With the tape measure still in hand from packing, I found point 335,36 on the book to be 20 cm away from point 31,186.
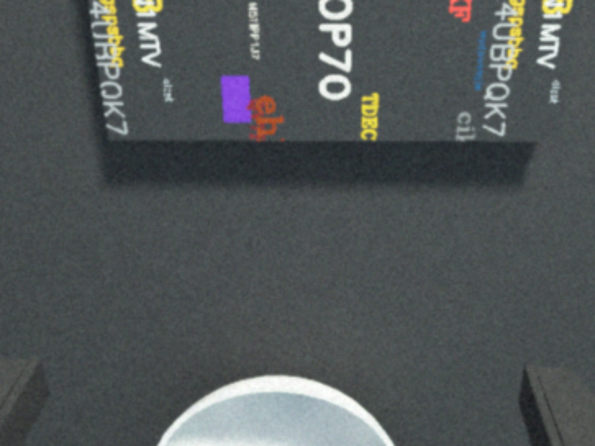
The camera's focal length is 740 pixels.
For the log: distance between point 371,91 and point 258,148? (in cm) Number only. 7.7
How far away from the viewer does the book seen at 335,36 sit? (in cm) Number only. 37.3
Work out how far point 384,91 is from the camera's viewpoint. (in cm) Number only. 38.5
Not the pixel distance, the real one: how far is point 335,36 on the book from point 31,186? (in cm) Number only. 20
